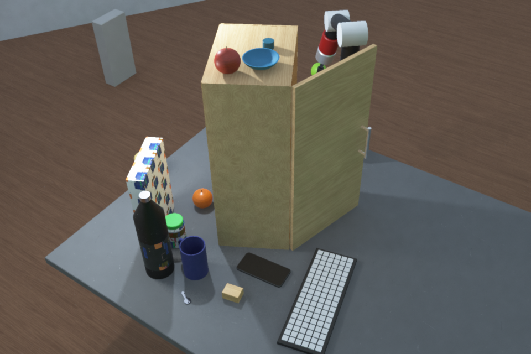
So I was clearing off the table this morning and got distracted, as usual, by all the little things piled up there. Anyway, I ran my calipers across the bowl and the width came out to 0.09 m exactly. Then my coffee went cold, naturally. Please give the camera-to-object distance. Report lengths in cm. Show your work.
Actual size ≈ 9.0 cm (given)
Opposite edges: (242, 58), (279, 58)
Apparent size = 279 - 242 = 37 px
Focal length ≈ 590 px
Depth = focal length × actual size / apparent size = 590 × 9.0 / 37 = 143.5 cm
